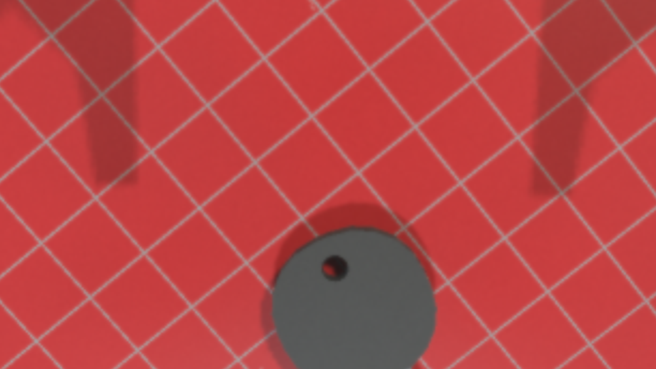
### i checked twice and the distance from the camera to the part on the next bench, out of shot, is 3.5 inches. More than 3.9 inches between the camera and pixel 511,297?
Yes

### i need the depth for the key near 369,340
Approx. 5 inches

